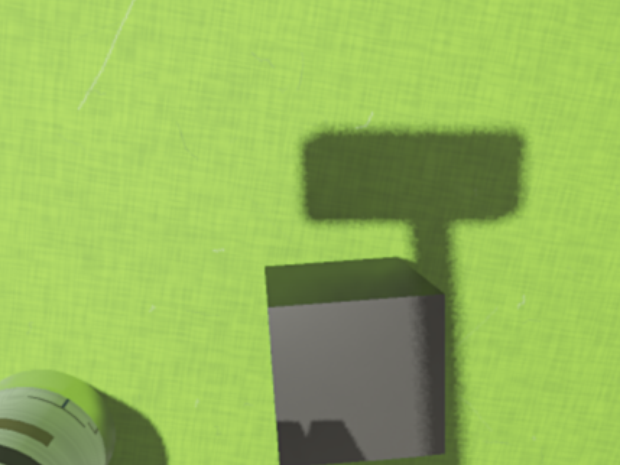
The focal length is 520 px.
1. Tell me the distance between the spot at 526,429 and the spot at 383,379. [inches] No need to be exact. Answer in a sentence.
Going straight from the spot at 526,429 to the spot at 383,379 covers 4 inches.
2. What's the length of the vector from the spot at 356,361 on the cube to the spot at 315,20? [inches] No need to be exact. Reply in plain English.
Straight-line distance, the spot at 356,361 on the cube to the spot at 315,20: 5 inches.
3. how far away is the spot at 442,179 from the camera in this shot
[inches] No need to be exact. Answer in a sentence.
Seen from the camera, the spot at 442,179 lies at a depth of 8 inches.
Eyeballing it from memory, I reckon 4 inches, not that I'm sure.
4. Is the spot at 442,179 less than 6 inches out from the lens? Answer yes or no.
no
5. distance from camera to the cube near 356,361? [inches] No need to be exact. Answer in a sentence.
Relative to the camera, the cube near 356,361 sits at a depth of 6 inches.
